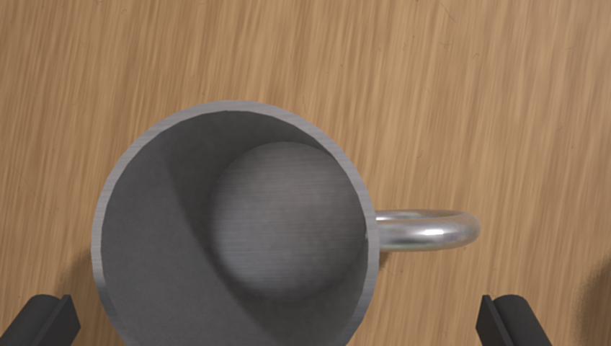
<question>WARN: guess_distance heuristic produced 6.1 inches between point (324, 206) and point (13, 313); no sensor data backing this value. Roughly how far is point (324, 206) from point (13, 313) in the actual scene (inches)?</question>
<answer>6.8 inches</answer>
